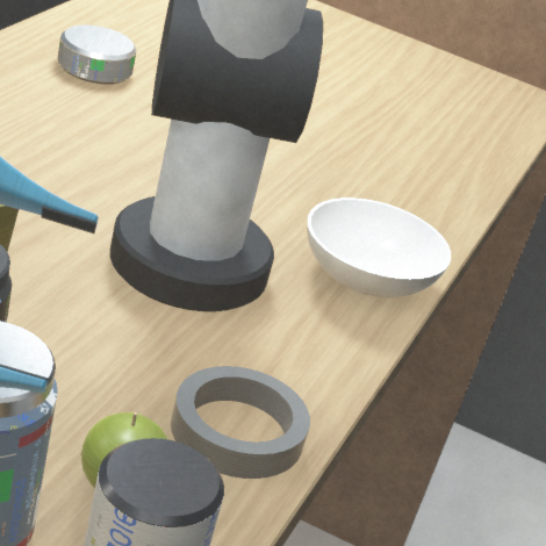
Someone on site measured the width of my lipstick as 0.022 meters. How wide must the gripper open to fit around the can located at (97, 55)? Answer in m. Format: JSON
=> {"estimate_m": 0.082}
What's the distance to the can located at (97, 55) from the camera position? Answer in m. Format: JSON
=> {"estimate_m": 1.359}
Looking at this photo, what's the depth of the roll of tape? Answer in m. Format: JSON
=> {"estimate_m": 0.972}
